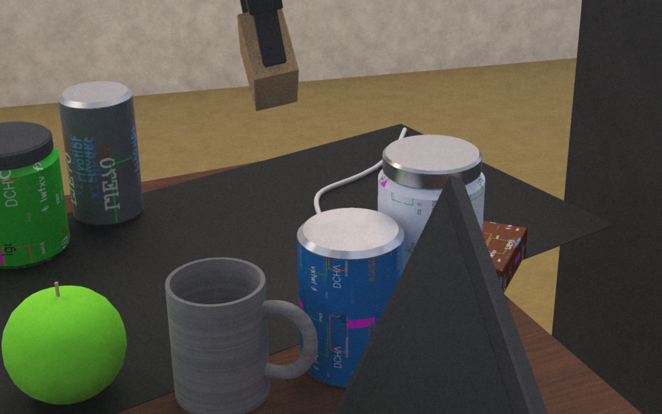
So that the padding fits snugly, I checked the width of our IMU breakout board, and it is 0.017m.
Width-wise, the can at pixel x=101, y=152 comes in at 0.064m.
